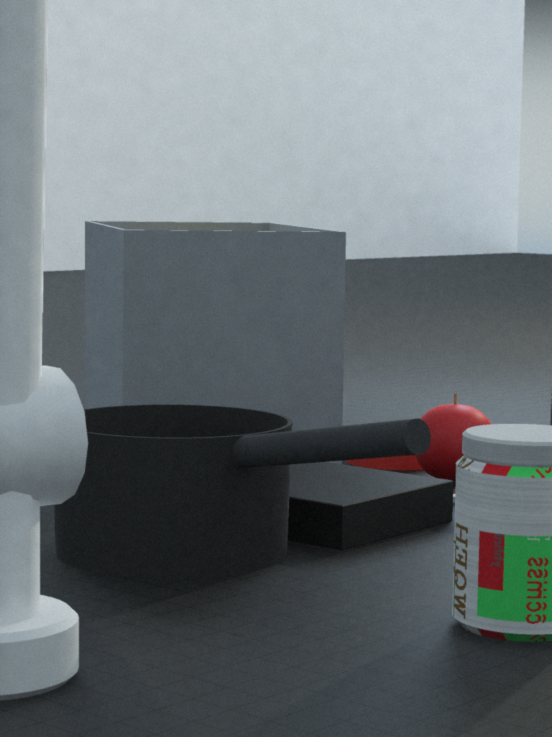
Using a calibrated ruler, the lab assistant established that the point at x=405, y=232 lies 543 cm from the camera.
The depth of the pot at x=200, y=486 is 101.5 cm.
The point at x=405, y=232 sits 543 cm from the camera.
